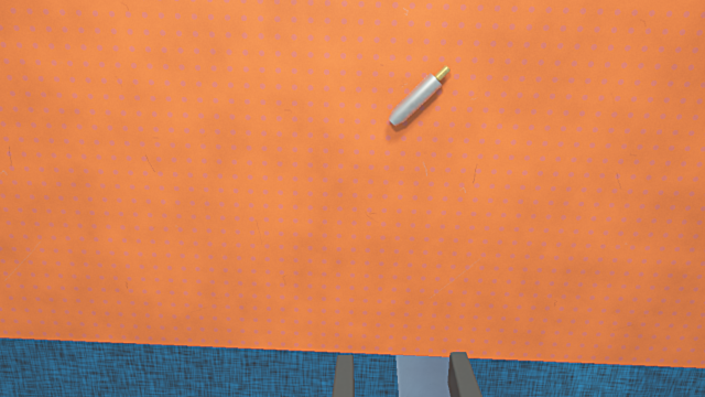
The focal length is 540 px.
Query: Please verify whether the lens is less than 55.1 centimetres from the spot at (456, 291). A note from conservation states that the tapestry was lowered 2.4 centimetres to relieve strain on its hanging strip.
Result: Yes.
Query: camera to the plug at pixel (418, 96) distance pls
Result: I'd estimate 36.1 centimetres.
